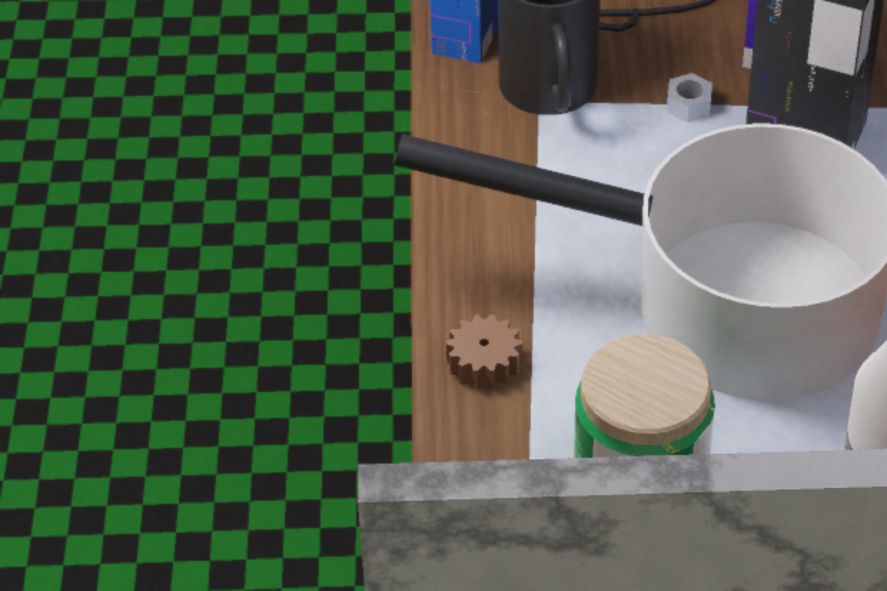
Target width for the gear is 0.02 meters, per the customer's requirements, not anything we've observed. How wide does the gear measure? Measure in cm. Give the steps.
Depth ≈ 155.0 cm
Edge pixels: (447, 352), (521, 352)
Size in the image = 521 − 447 = 74 px
Focal length ≈ 2330 px
Physical size = depth × size in the image / focal length = 155.0 × 74 / 2330 = 4.9 cm
